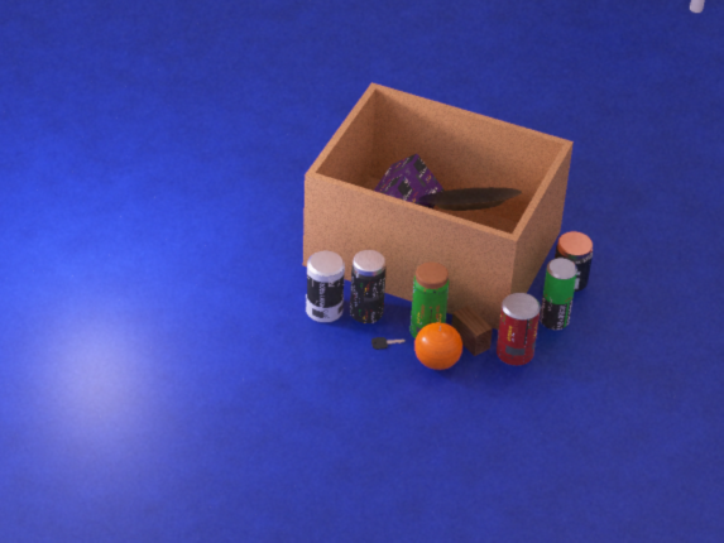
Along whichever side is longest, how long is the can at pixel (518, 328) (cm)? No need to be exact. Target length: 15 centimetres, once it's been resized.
about 13 centimetres
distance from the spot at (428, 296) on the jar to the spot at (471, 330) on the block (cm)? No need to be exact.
about 11 centimetres
